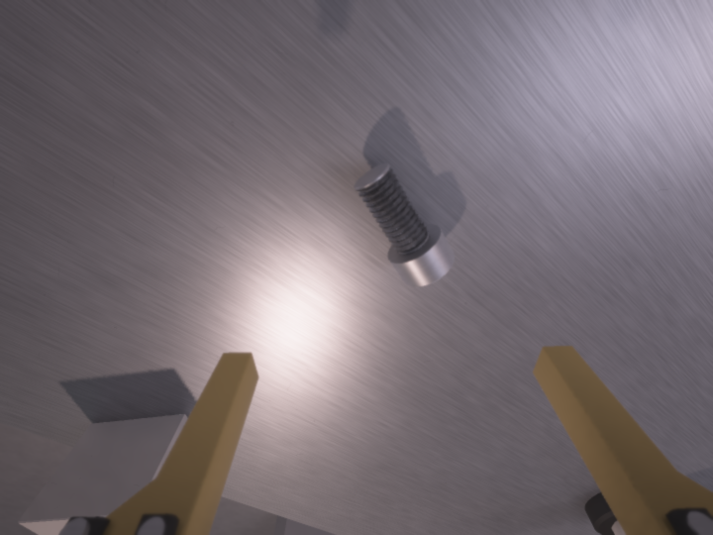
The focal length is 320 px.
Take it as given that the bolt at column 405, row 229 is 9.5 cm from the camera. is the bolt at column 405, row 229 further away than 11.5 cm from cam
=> no
